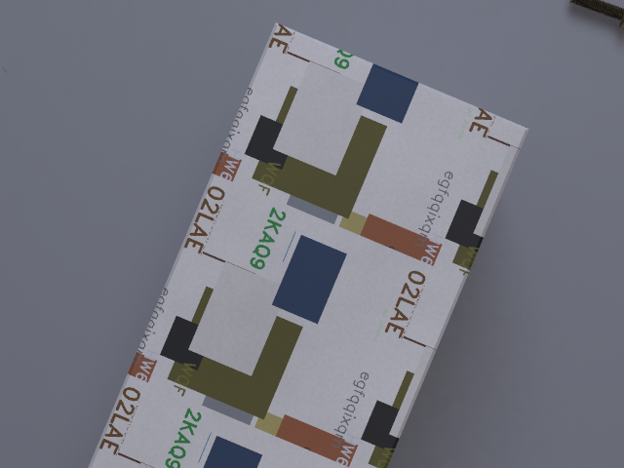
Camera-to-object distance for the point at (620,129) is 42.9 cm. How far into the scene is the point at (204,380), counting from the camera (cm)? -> about 35.2 cm
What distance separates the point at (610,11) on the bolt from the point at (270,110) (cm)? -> about 12.7 cm
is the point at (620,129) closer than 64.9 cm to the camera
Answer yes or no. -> yes
